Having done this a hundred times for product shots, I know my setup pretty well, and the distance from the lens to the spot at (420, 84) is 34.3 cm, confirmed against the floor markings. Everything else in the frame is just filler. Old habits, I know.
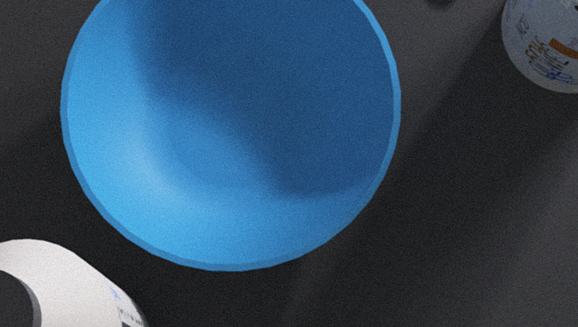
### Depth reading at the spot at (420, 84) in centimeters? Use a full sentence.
The camera depth at the spot at (420, 84) is 34.3 cm.

